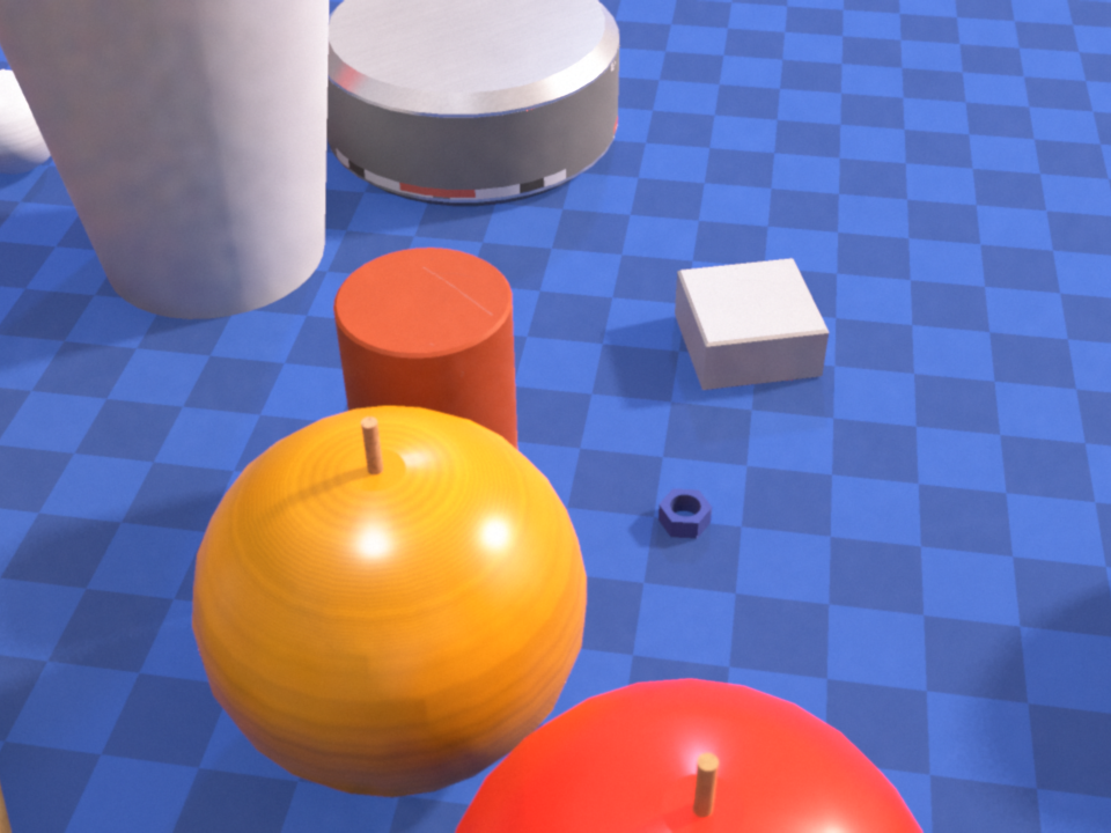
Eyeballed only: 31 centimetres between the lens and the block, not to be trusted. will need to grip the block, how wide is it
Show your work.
Distance from the camera ≈ 33.2 cm
Endpoints: (680, 331), (819, 315)
Apparent span = √((819 − 680)² + (331 − 315)²) = 140 px
Focal length ≈ 1410 px
Real span = distance from the camera × apparent span ÷ focal length = 33.2 × 140 ÷ 1410 = 3.3 cm
